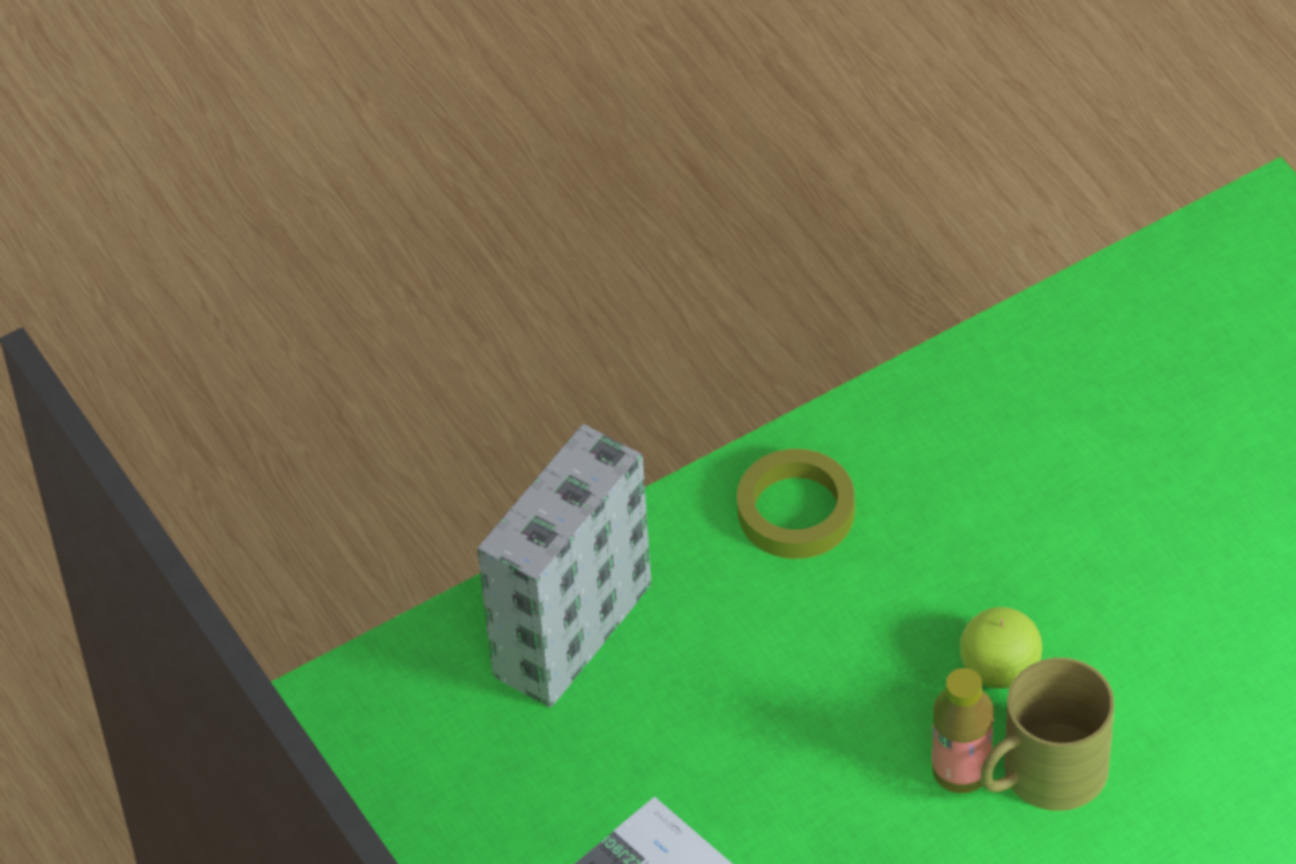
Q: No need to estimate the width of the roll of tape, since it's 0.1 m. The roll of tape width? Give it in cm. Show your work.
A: Physical span = 10.0 cm (as stated)
There's nothing to calculate: the width is 10.0 cm.
